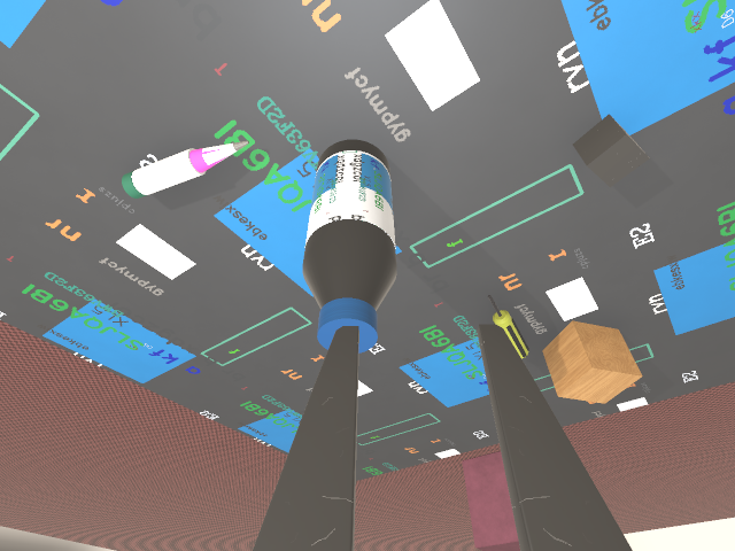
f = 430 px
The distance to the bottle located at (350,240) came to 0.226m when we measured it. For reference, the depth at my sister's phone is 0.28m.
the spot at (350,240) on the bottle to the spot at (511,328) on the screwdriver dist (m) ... 0.26
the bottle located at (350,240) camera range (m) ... 0.226
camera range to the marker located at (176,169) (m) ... 0.295
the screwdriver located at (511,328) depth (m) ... 0.426
